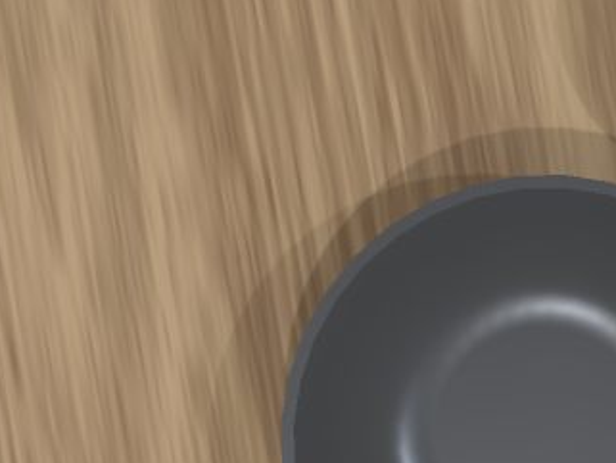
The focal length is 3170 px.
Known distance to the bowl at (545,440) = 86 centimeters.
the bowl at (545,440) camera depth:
86 centimeters
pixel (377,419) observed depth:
85.7 centimeters
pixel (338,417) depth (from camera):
84.9 centimeters
